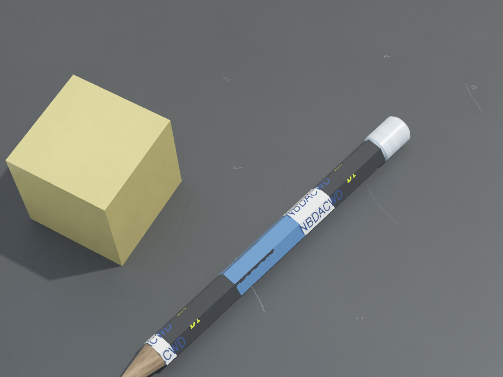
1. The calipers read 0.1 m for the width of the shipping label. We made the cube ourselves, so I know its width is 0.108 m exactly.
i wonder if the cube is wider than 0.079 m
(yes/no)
yes
